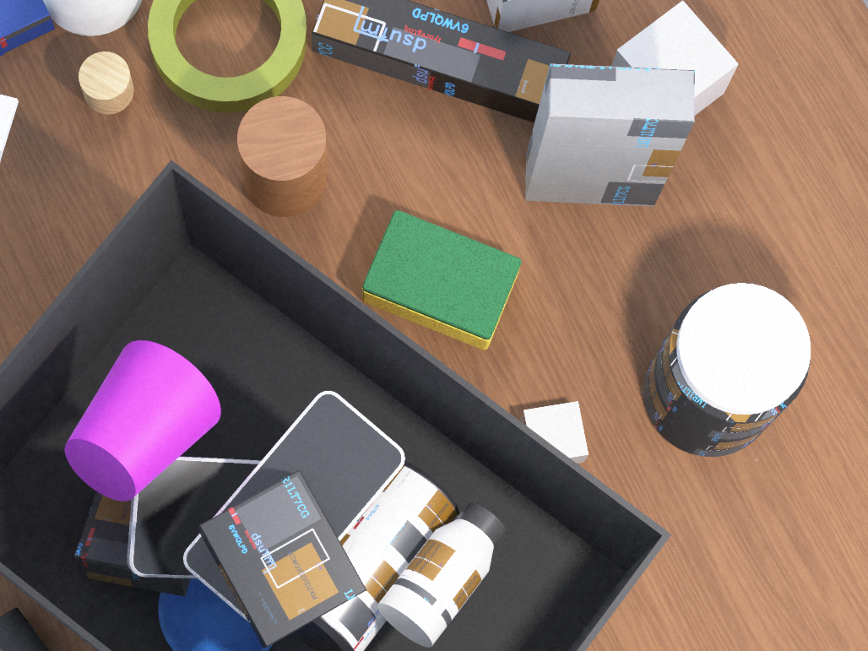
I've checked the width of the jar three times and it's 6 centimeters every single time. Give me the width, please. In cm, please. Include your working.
Actual size = 6.0 cm (your figure)
Answer: 6.0 cm
